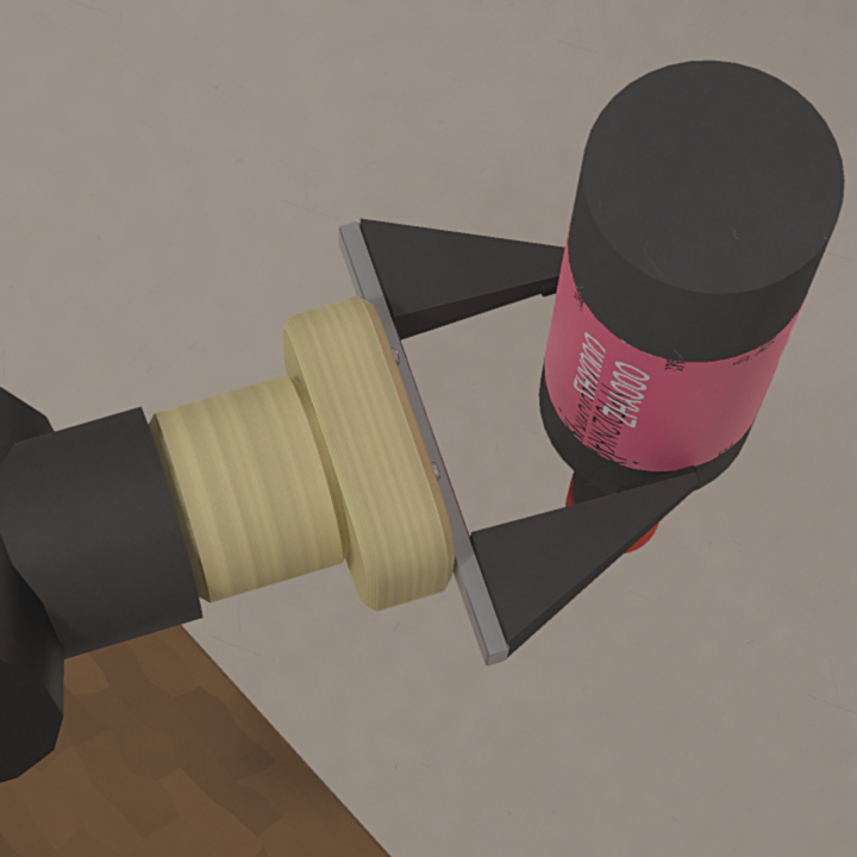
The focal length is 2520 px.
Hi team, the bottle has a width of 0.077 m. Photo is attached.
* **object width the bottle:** 0.077 m
